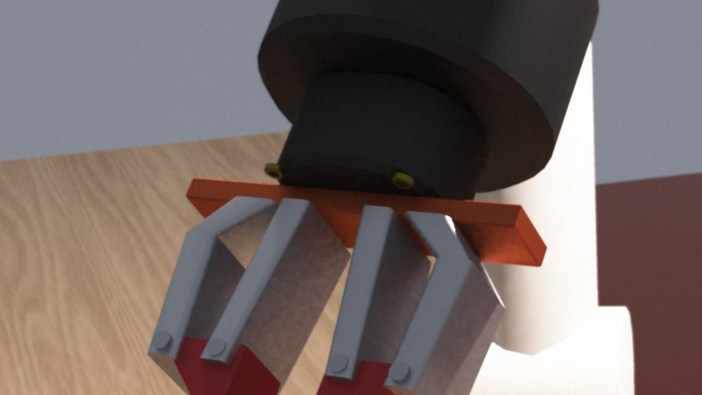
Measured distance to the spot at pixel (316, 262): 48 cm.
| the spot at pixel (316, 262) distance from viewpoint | 48 cm. |
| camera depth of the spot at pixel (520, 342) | 87 cm. |
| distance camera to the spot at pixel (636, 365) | 409 cm. |
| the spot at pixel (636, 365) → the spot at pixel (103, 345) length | 273 cm. |
